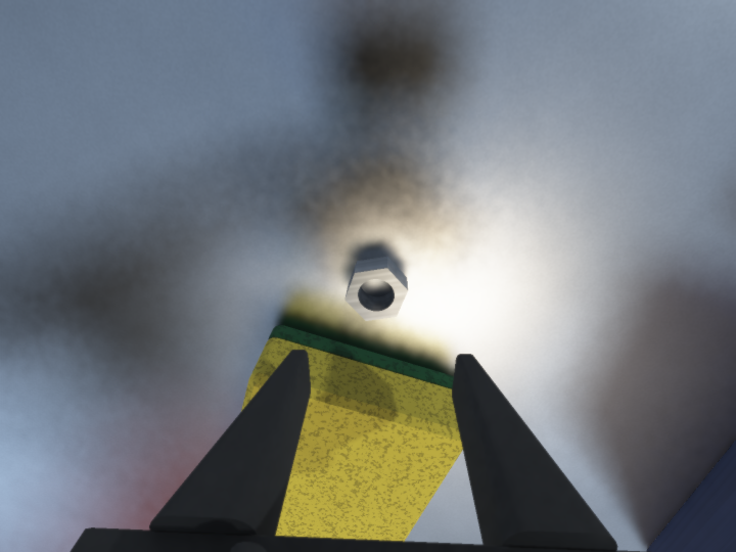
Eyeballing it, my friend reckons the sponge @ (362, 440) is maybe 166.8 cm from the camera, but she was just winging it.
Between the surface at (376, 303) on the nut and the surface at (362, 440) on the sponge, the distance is 4 cm.
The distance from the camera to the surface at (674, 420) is 13.8 cm.
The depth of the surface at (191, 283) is 12.4 cm.
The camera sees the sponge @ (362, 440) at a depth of 11.4 cm.
